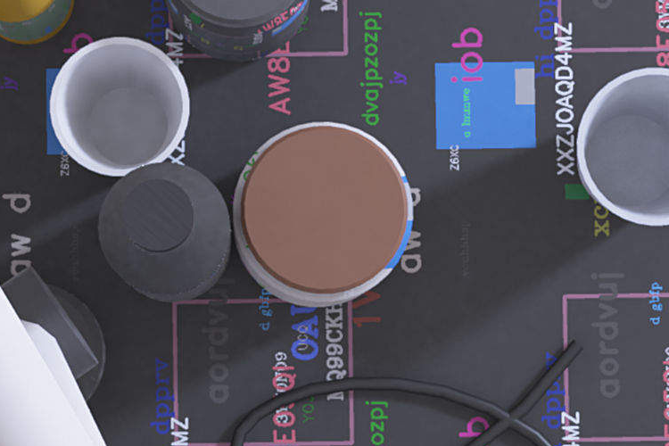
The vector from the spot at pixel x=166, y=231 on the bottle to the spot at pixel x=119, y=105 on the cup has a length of 24.1 centimeters.
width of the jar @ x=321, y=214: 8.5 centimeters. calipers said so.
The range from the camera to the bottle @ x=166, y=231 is 108.3 centimeters.
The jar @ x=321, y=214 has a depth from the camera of 119.7 centimeters.
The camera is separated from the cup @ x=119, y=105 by 131.3 centimeters.
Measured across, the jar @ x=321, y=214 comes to 8.5 centimeters.
